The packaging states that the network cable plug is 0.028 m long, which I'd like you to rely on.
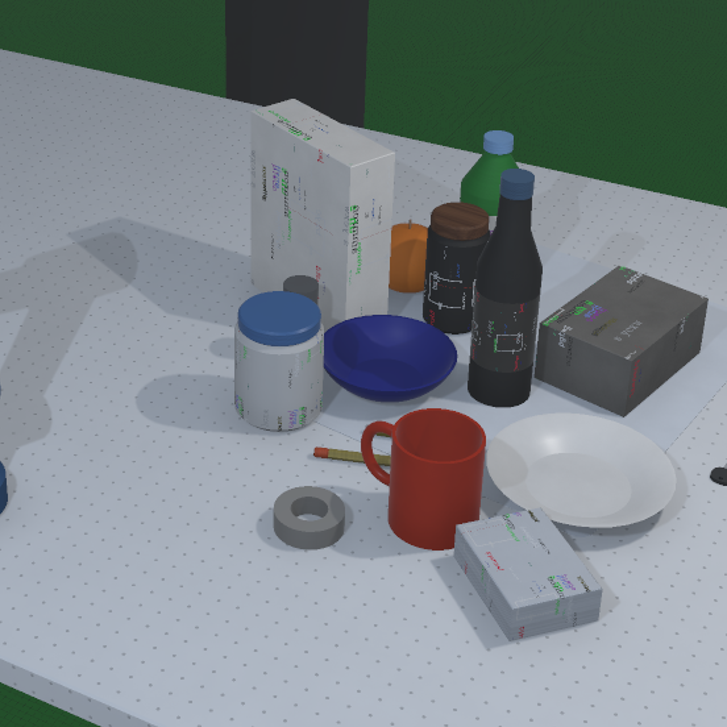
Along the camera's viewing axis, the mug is 1.26 m out.
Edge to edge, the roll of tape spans 0.06 m.
